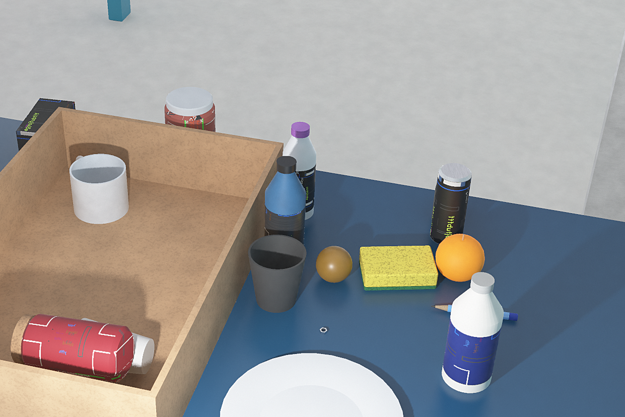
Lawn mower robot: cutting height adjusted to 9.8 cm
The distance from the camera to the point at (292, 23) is 378 cm.
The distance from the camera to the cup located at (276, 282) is 149 cm.
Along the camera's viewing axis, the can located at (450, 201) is 163 cm out.
